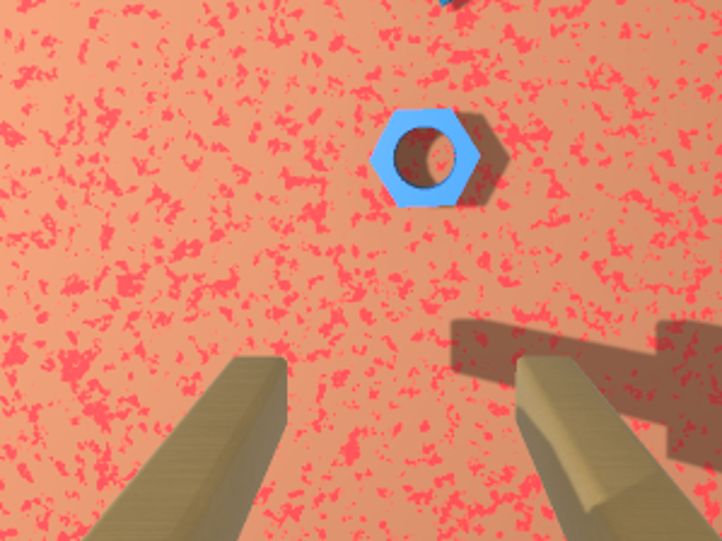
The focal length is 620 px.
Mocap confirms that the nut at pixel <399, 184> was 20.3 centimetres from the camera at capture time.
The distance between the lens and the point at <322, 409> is 24 centimetres.
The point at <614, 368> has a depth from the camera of 22.4 centimetres.
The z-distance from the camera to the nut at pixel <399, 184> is 20.3 centimetres.
